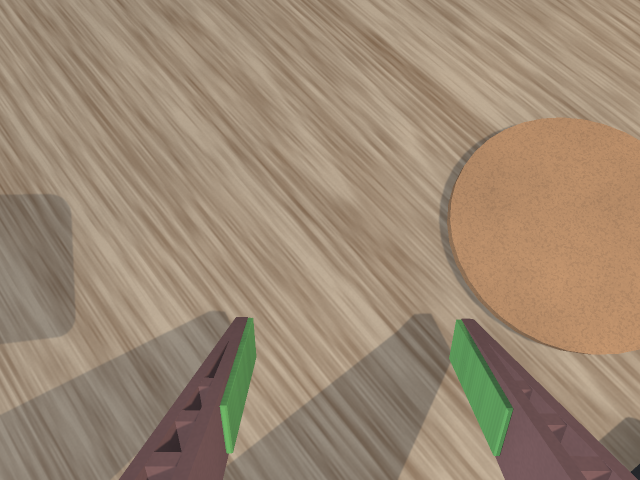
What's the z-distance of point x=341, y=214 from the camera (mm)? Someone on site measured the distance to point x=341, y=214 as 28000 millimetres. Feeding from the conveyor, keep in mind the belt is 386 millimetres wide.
About 137 millimetres, going by the photo. Is 28000 millimetres a typo?
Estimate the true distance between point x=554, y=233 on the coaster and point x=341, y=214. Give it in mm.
Around 74 millimetres, point to point.
